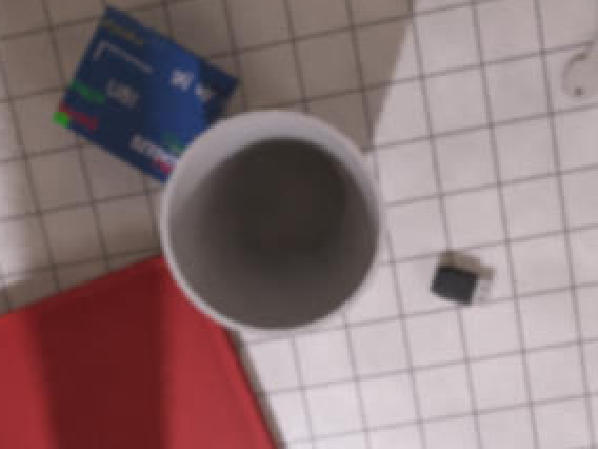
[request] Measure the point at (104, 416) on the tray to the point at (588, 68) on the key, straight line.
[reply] ~319 millimetres
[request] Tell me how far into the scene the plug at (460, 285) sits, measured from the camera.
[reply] ~436 millimetres
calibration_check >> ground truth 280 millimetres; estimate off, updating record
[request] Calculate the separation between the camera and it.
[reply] 280 millimetres
